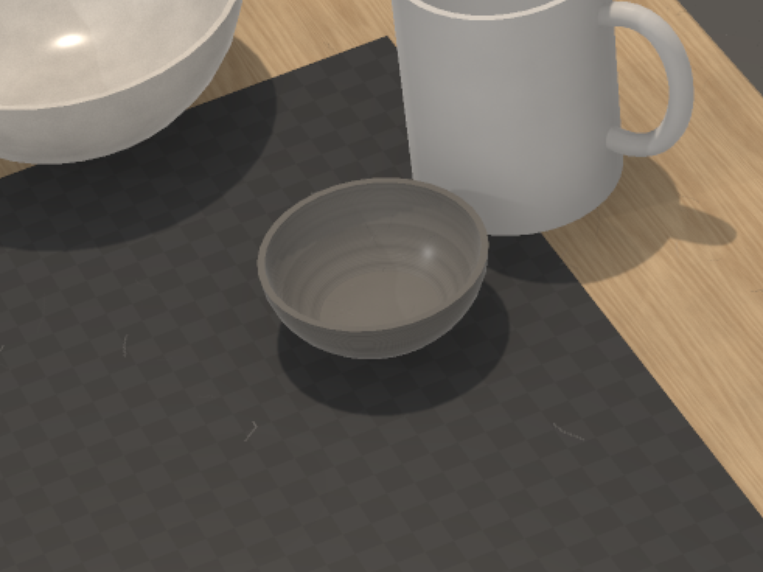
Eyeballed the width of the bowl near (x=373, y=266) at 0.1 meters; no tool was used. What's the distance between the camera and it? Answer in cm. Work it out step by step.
Real span ≈ 9.1 cm
Endpoints: (258, 268), (485, 268)
Span in pixels = 485 − 258 = 227 px
Focal length ≈ 3420 px
Depth = focal length × real span / span in pixels = 3420 × 9.1 / 227 = 137.1 cm
